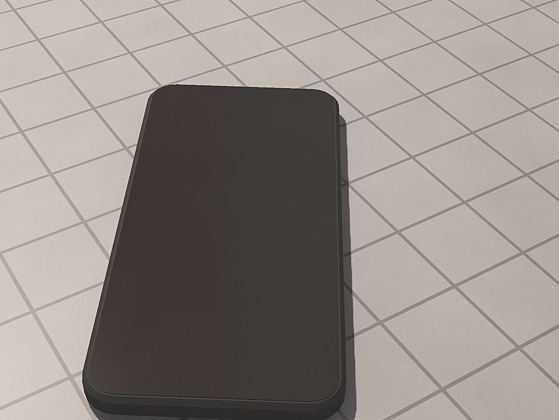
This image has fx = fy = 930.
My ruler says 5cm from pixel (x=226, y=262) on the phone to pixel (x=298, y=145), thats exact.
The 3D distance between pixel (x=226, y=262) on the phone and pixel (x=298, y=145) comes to 5cm.
